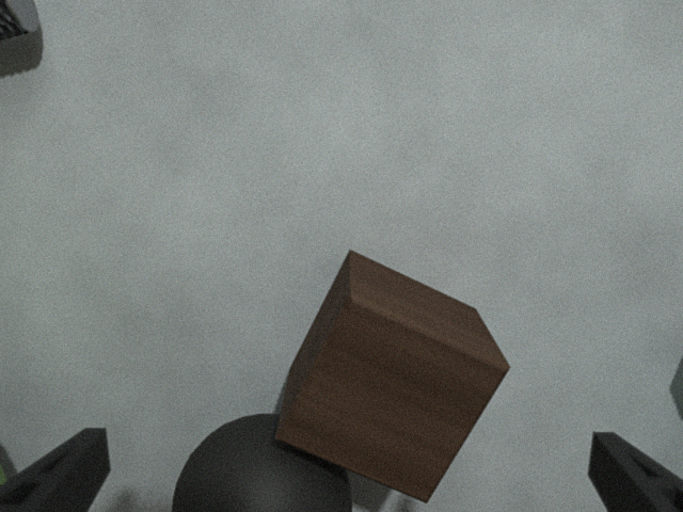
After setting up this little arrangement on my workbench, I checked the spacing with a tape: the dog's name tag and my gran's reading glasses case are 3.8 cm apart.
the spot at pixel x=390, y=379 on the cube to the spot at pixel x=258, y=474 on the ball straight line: 4.8 cm
